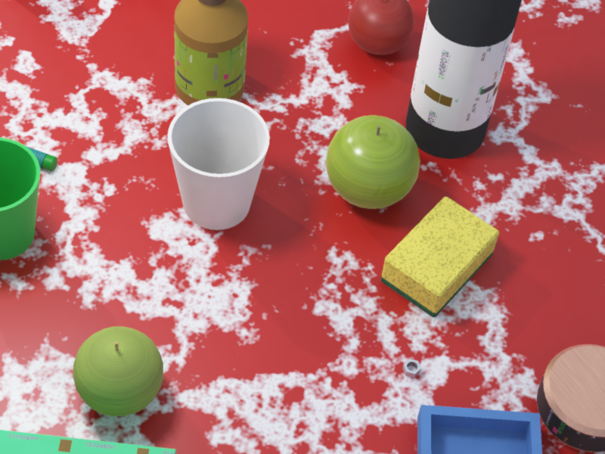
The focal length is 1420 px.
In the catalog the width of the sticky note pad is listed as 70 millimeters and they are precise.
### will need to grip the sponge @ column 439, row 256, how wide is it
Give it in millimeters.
66 millimeters

